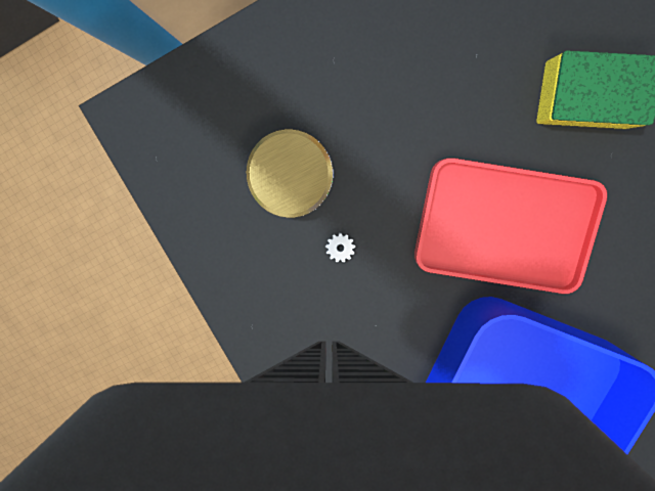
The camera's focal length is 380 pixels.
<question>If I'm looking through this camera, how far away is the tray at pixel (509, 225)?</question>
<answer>0.41 m</answer>
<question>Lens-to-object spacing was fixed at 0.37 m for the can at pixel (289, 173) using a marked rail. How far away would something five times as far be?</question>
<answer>1.85 m</answer>
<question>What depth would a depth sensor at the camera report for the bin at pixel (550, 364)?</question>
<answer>0.43 m</answer>
